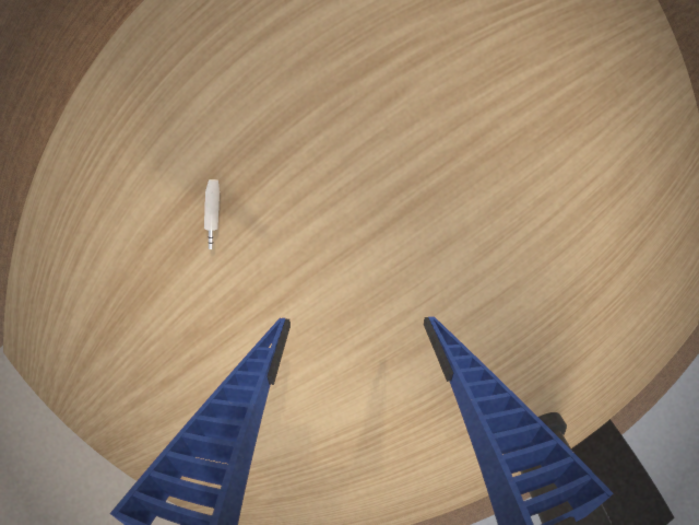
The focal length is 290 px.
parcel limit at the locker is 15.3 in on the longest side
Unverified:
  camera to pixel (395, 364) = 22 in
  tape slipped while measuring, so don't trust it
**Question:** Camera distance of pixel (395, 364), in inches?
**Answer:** 8.5 in.

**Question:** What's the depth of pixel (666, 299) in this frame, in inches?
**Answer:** 8.4 in.

